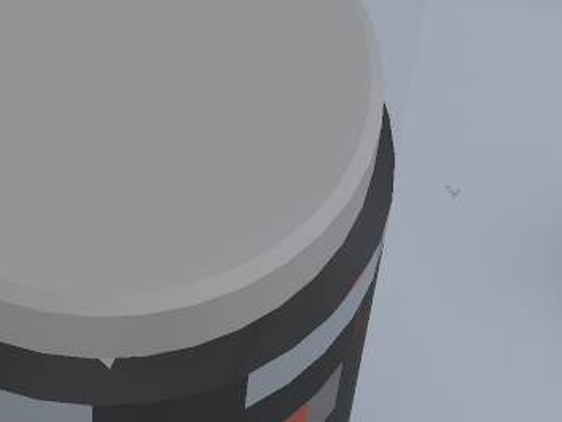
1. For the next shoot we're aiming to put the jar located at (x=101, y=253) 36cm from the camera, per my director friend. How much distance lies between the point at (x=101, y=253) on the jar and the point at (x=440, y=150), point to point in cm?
19
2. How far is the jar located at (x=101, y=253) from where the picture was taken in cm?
31.6
